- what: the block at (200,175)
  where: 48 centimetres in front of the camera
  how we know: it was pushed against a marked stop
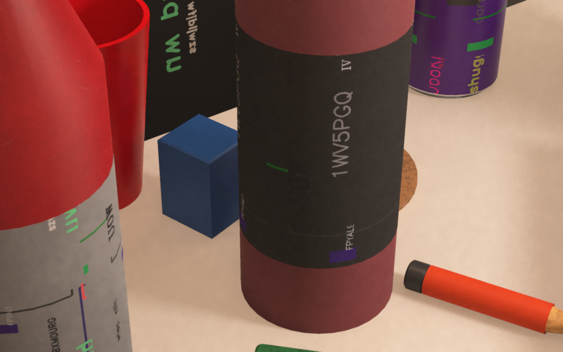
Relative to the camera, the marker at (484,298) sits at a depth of 45 centimetres.
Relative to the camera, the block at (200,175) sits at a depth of 48 centimetres.
